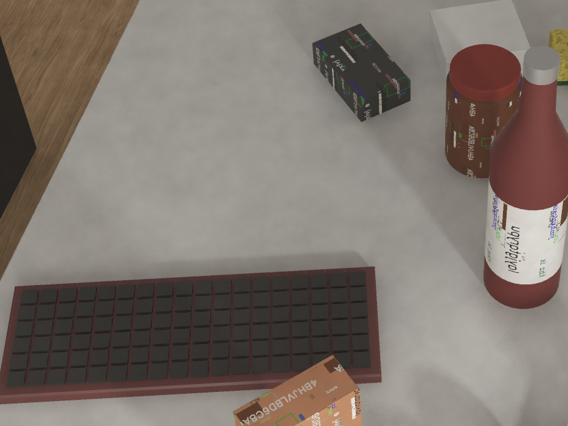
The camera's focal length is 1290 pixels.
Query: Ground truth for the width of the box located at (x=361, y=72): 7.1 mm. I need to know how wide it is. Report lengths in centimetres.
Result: That 7.1 mm doesn't fit this picture. I'd estimate 7.1 cm.
